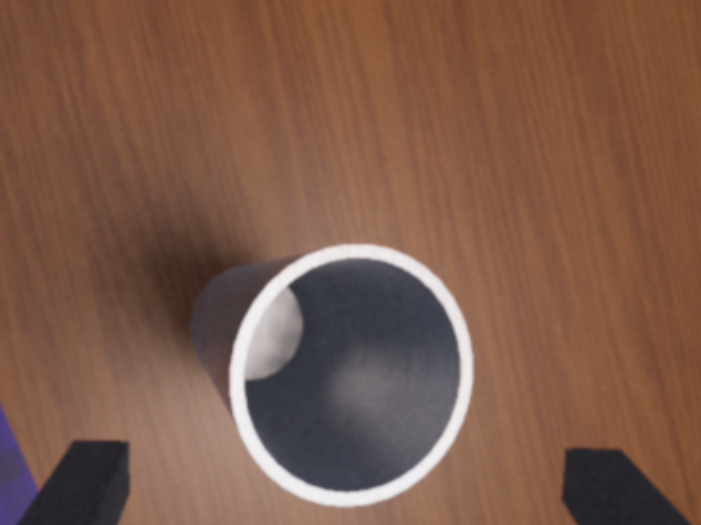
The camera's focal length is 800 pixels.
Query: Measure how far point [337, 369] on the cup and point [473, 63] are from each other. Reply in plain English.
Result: My estimate is 15 cm.
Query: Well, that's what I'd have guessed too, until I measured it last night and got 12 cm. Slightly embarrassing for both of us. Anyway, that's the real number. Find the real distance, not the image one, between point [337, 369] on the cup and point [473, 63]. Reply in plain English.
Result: Straight line: 12 cm.
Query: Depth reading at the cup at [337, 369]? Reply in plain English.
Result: 23 cm.
